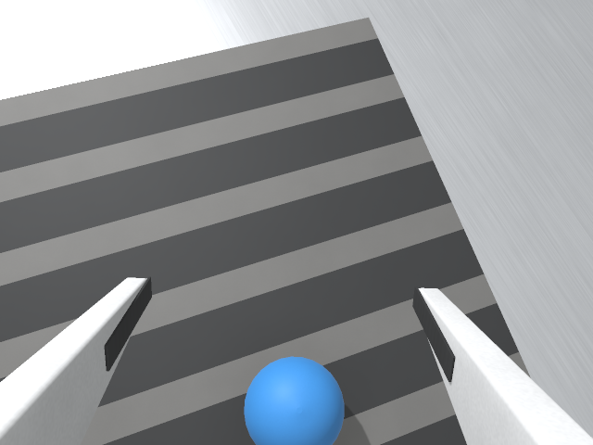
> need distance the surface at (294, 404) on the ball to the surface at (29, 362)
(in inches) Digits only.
7.7
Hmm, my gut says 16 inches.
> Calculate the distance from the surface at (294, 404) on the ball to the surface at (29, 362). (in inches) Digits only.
7.7
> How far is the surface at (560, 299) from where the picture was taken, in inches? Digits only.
14.1
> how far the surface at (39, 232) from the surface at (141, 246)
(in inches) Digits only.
2.6
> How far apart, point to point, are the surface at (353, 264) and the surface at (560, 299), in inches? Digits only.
5.8
